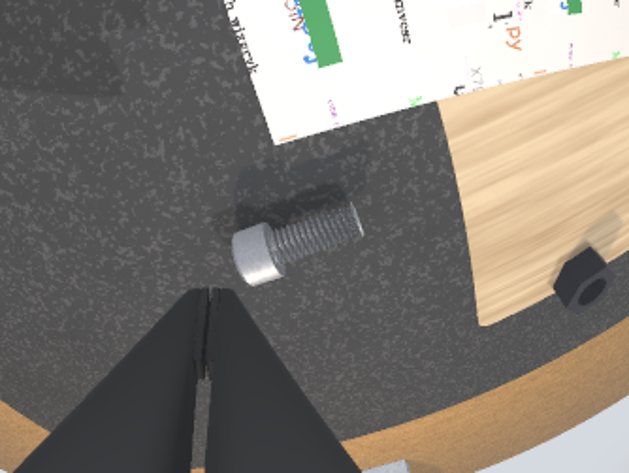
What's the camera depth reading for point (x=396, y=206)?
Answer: about 18.2 centimetres
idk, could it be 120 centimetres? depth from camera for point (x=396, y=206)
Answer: about 18.2 centimetres
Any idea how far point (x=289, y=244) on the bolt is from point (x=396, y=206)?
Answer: about 5.4 centimetres
